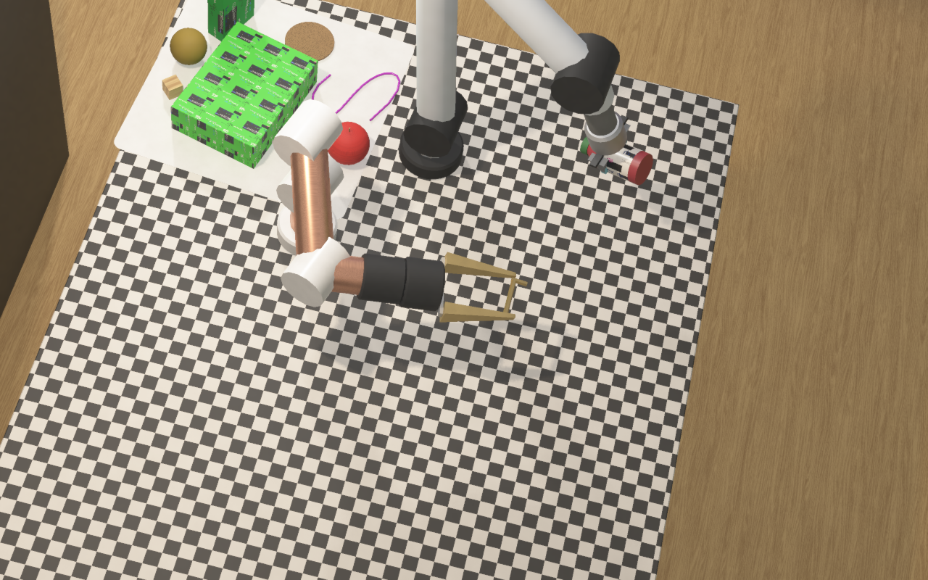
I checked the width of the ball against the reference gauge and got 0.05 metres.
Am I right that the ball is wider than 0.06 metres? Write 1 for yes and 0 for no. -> 0
